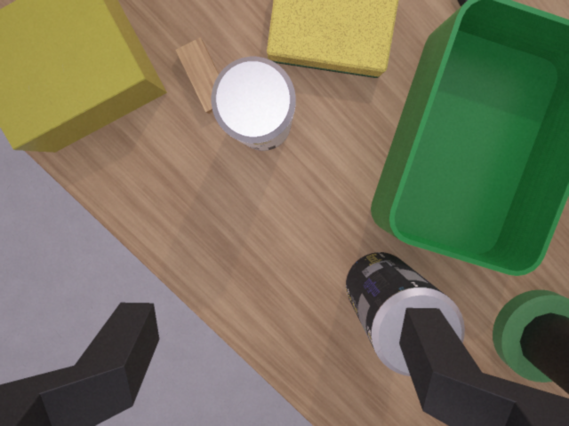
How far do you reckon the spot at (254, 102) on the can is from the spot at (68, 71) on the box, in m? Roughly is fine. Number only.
0.17
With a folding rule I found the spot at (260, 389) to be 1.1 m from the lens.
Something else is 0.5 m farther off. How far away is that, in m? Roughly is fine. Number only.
1.6
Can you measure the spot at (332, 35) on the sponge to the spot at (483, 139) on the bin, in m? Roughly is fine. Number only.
0.17
